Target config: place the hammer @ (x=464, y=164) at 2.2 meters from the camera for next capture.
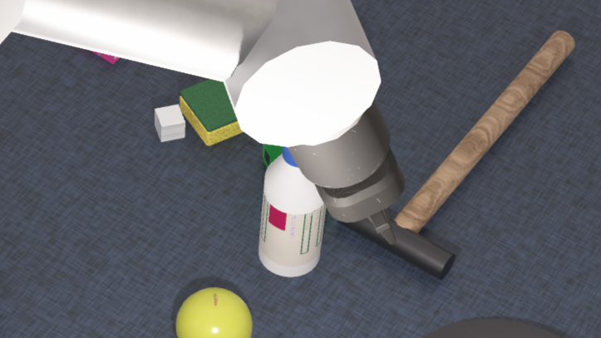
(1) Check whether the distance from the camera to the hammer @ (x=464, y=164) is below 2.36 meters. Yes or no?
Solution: yes
